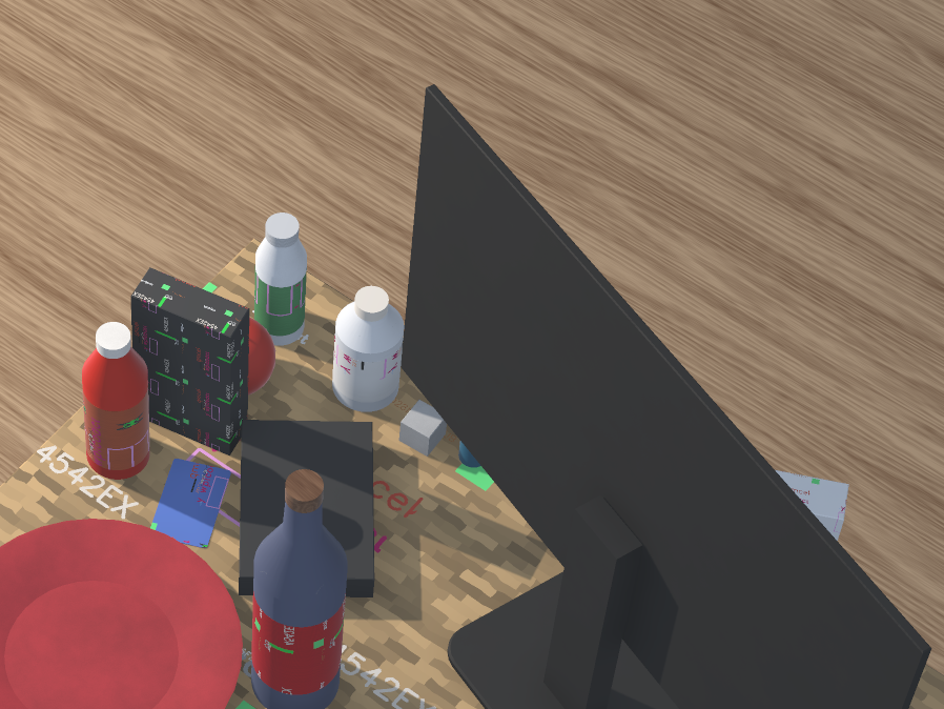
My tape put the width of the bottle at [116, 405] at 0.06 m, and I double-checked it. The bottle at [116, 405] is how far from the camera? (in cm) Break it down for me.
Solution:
Physical size = 6.0 cm, as given
Endpoints: (83, 401), (148, 399)
Size in pixels = √((148 − 83)² + (401 − 399)²) = 65 px
Focal length ≈ 3010 px
Distance = focal length × physical size ÷ size in pixels = 3010 × 6.0 ÷ 65 = 277.8 cm
